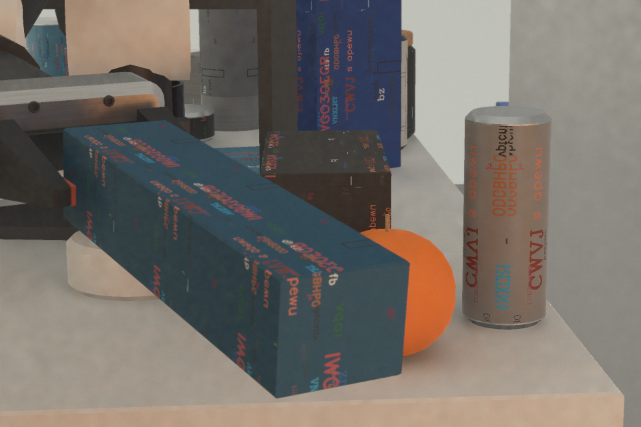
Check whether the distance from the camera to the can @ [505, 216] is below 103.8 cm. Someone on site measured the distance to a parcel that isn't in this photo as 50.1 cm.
Yes.

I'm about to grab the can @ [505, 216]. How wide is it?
5.2 cm.

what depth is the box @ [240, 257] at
41.9 cm.

